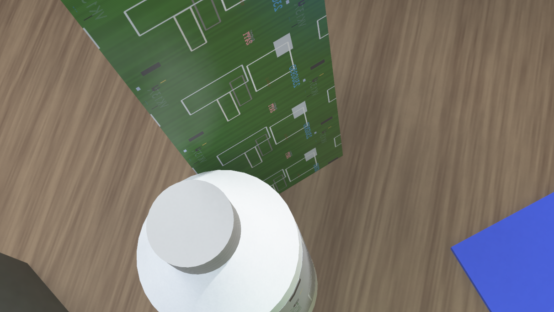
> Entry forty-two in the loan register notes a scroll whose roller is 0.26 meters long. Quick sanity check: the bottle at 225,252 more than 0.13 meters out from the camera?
yes
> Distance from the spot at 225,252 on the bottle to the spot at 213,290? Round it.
0.02 meters
